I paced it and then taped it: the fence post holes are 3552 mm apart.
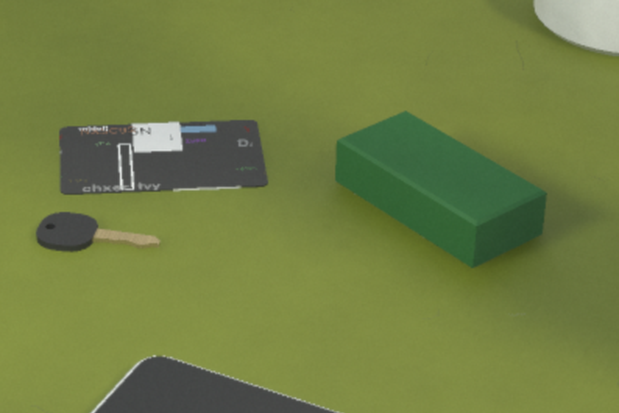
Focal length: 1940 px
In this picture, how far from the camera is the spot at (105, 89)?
866 mm
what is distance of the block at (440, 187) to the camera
762 mm
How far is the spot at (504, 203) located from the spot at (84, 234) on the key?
165 mm
